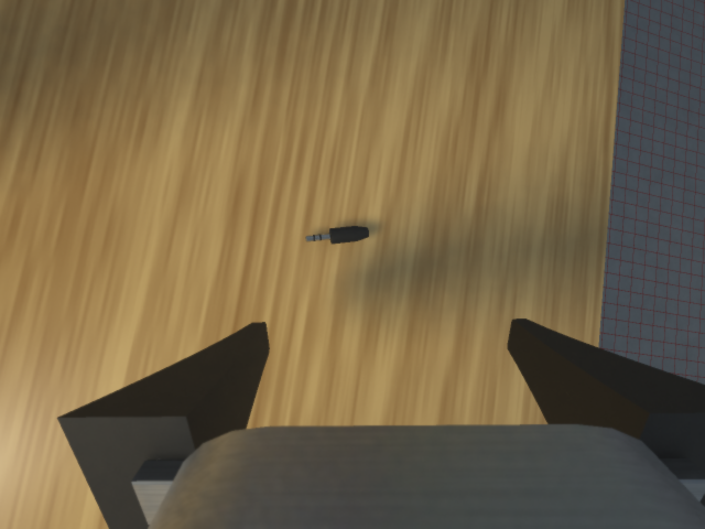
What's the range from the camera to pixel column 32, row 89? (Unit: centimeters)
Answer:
16
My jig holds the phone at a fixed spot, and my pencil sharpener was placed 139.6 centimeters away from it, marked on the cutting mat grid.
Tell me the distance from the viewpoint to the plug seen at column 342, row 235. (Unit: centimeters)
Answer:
17.6
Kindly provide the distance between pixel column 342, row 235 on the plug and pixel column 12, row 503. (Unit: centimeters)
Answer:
19.8
